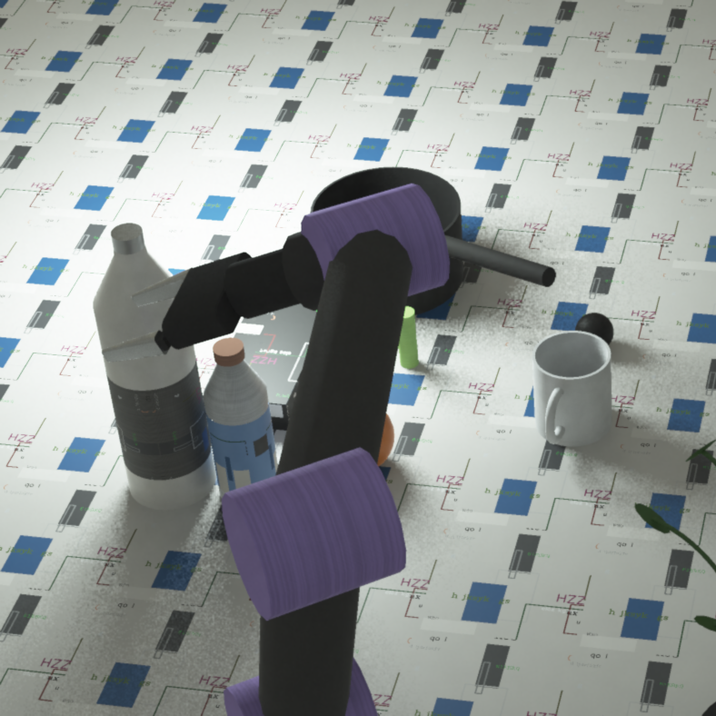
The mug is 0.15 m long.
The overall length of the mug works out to 0.15 m.
